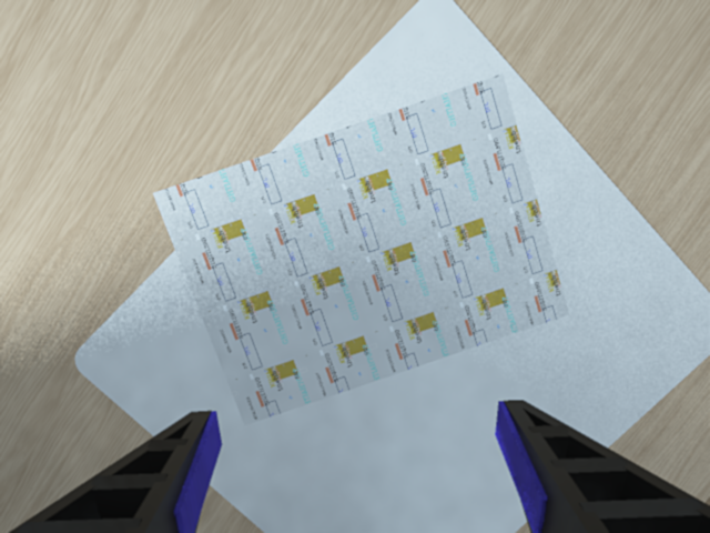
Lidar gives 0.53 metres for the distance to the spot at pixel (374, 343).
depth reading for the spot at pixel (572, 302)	0.535 metres.
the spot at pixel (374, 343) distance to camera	0.53 metres.
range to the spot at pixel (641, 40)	0.501 metres.
